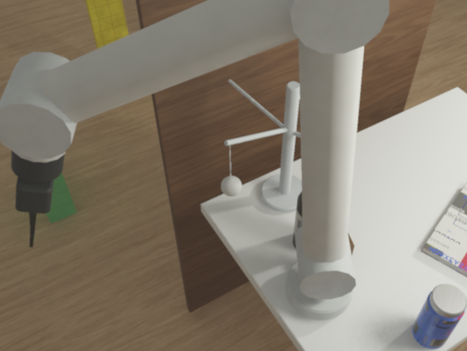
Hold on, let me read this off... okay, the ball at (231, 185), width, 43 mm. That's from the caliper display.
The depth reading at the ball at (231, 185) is 1140 mm.
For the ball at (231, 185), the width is 43 mm.
